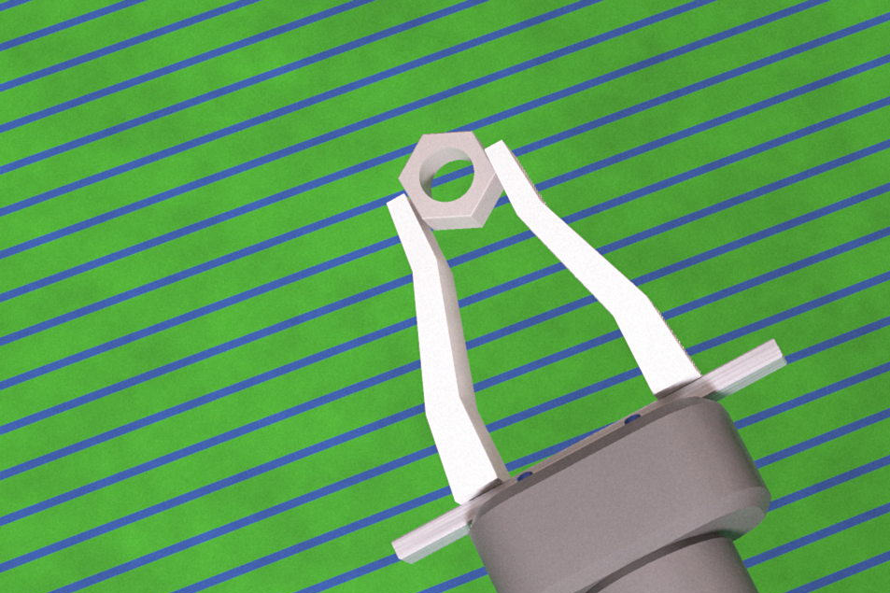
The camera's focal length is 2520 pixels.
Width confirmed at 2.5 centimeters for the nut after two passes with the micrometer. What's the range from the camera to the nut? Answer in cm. It's 73.3 centimeters away.
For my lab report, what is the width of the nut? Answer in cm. 2.5 centimeters
